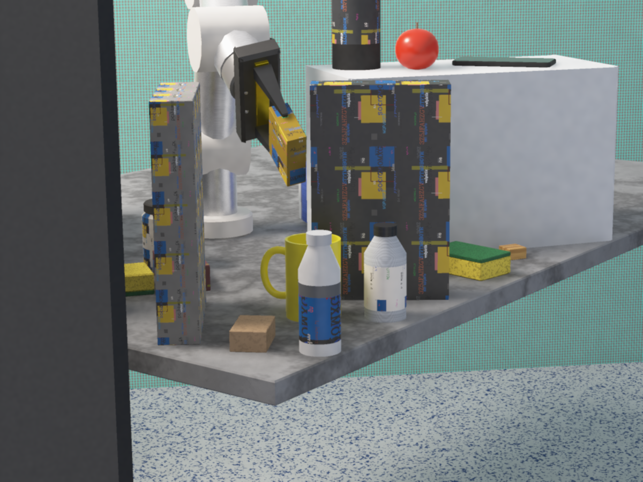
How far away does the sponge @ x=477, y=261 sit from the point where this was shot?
roughly 201cm
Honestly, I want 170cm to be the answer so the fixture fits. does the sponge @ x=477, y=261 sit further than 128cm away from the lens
yes
